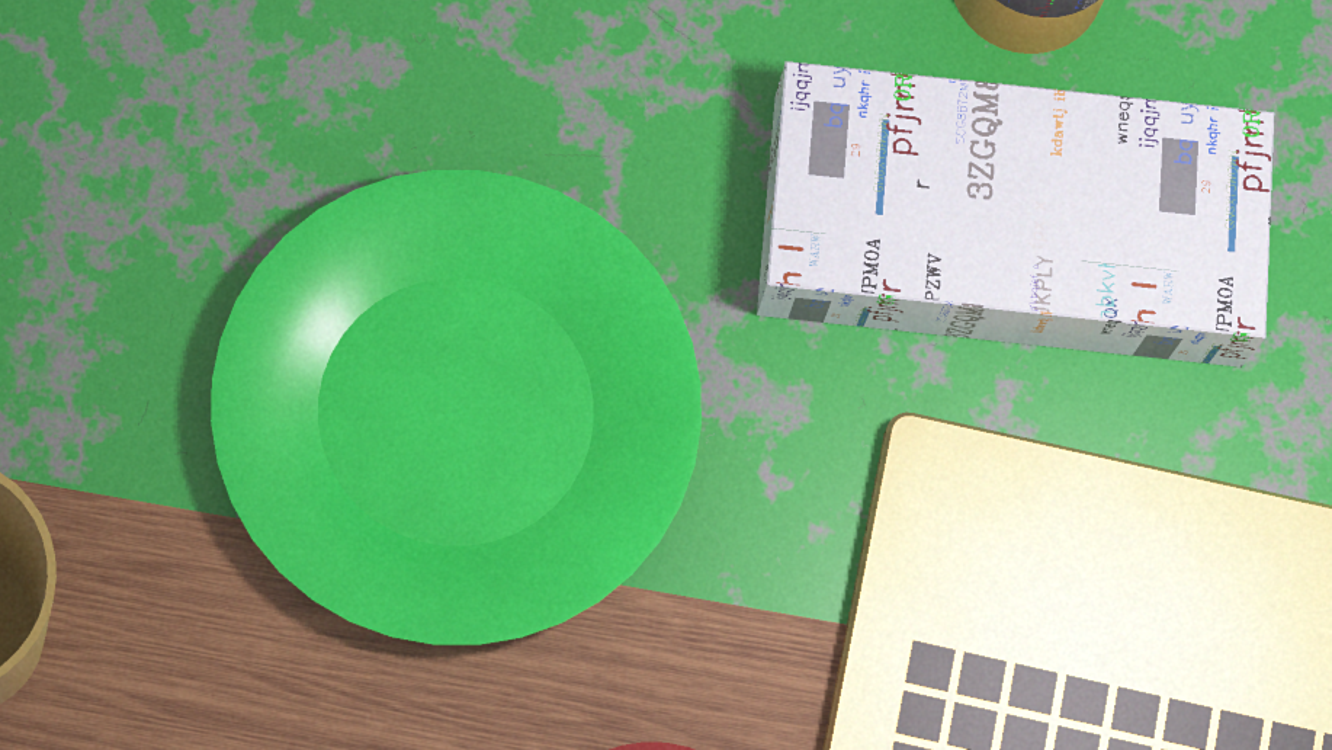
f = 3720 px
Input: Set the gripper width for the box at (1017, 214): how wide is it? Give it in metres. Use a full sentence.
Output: The span of the box at (1017, 214) from edge to edge is 0.1 m.
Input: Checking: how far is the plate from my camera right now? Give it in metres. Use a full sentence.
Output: The distance between the lens and the plate is 1.4 m.
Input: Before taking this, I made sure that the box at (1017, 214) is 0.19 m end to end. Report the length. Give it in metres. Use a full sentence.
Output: The span of the box at (1017, 214) along its longest direction is 0.19 m.
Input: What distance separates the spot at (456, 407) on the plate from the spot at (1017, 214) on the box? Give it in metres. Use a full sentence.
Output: Measured in 3D, the distance from the spot at (456, 407) on the plate to the spot at (1017, 214) on the box is 0.23 m.
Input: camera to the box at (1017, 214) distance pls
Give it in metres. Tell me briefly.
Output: The box at (1017, 214) sits 1.41 m from the camera.
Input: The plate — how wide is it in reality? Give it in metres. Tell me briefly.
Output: The width of the plate is 0.19 m.
